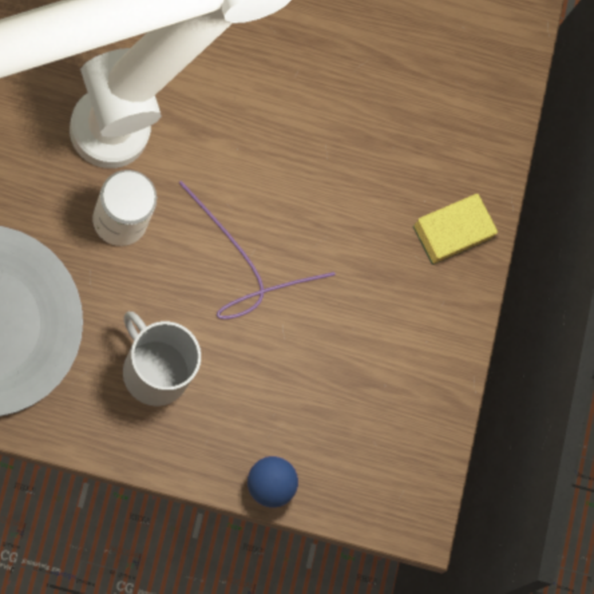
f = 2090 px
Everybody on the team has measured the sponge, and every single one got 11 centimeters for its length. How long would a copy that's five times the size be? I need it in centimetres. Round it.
55 centimeters
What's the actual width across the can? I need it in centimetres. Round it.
about 8 centimeters
